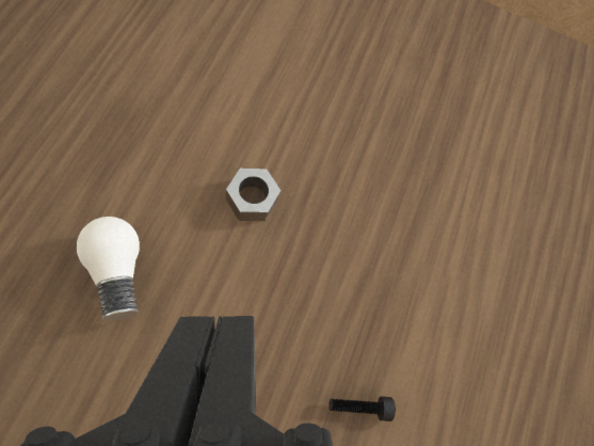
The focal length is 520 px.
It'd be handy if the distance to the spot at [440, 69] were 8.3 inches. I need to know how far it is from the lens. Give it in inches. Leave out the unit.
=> 13.7
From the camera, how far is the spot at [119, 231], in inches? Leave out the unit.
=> 9.7
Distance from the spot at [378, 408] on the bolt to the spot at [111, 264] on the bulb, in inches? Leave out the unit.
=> 5.7
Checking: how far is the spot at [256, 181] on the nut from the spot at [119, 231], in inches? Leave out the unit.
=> 3.1
